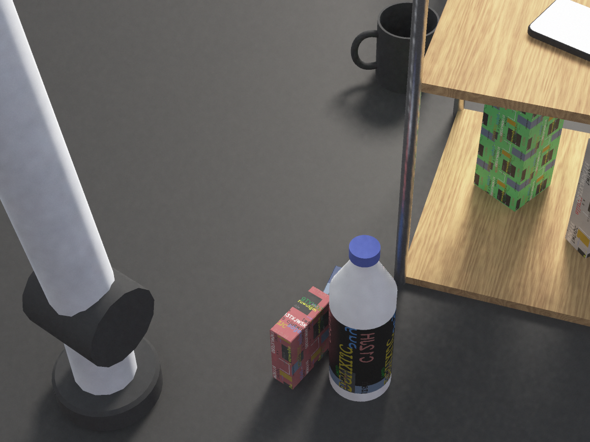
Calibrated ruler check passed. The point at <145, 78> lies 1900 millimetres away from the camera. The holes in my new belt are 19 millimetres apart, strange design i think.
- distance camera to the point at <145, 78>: 1900 millimetres
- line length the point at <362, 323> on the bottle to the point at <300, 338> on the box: 112 millimetres
